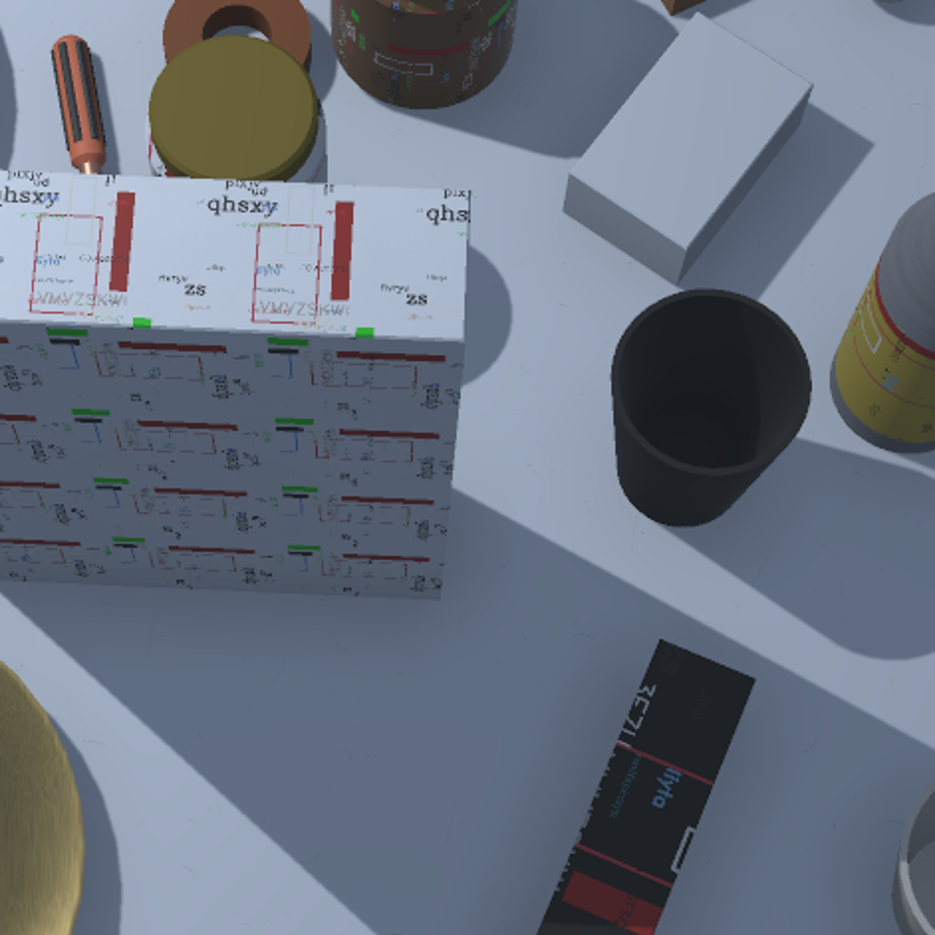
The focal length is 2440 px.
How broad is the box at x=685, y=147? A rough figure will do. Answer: That'd be about 7 cm.
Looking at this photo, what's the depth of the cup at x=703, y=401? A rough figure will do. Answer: Roughly 106 cm.
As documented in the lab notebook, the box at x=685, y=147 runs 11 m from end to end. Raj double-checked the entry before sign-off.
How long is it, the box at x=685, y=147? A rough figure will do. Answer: Roughly 11 cm. The 11 m figure must have the wrong number or unit.
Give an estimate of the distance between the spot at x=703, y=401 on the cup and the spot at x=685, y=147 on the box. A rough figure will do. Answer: 11 cm
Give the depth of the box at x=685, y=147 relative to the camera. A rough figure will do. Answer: It's 108 cm away.
